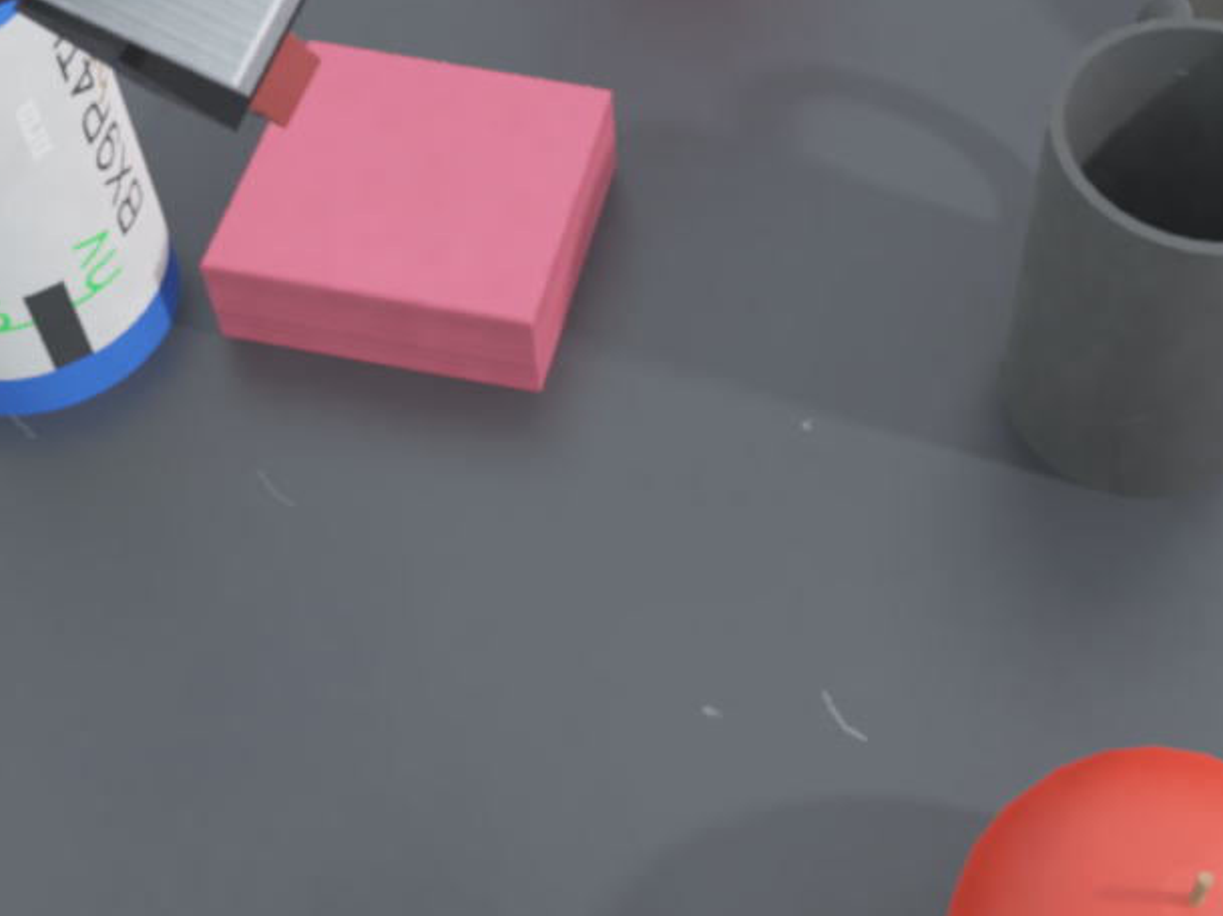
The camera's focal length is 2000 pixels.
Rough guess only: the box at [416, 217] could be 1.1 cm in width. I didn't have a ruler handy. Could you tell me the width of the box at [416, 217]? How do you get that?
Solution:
Depth ≈ 49.2 cm
Endpoints: (242, 182), (586, 244)
Span in pixels = √((586 − 242)² + (244 − 182)²) = 350 px
True span = depth × span in pixels / focal length = 49.2 × 350 / 2000 = 8.6 cm
